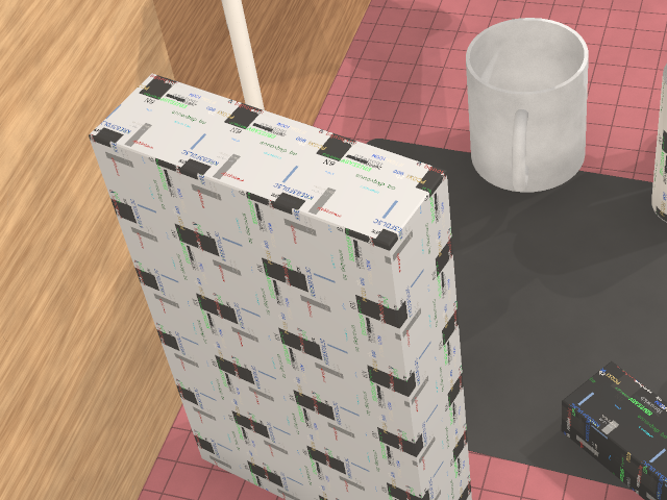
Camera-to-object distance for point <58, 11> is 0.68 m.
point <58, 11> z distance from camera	0.68 m
